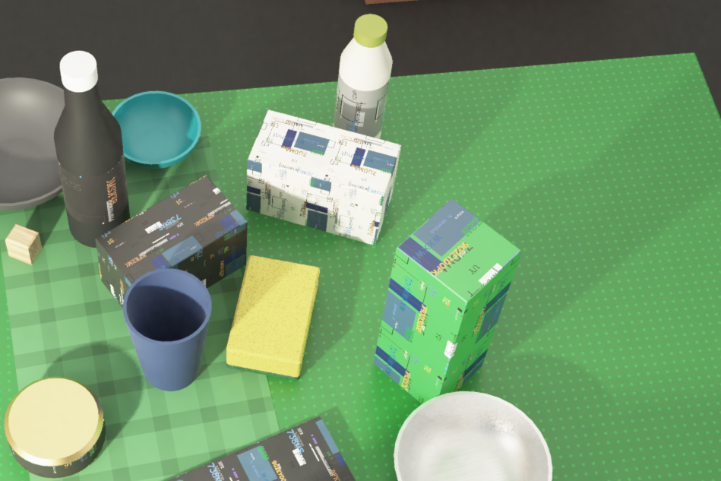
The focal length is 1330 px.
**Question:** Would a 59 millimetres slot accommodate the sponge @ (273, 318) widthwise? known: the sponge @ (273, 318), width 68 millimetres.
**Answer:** No

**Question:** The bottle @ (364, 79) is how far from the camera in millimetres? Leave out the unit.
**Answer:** 1258

